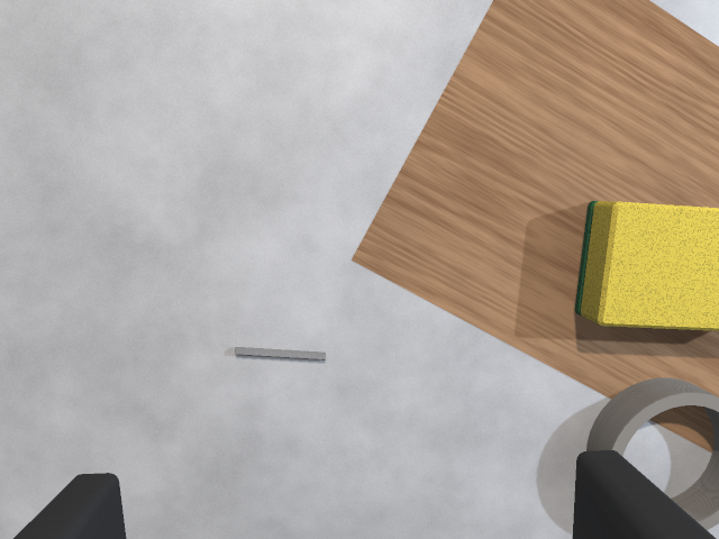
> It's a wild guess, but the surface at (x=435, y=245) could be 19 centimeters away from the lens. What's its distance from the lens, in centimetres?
~29.2 centimeters
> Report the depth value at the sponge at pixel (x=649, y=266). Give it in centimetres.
~27.3 centimeters
